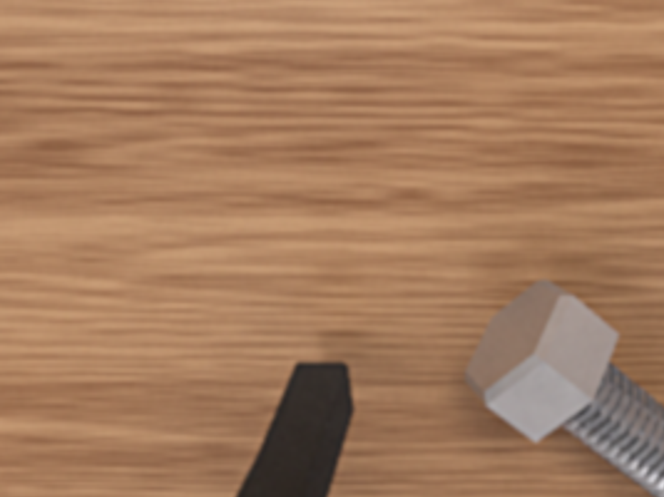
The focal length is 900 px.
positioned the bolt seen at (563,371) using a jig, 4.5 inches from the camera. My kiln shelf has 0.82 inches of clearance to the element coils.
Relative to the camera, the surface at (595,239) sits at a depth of 4.8 inches.
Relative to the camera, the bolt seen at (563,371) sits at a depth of 4.5 inches.
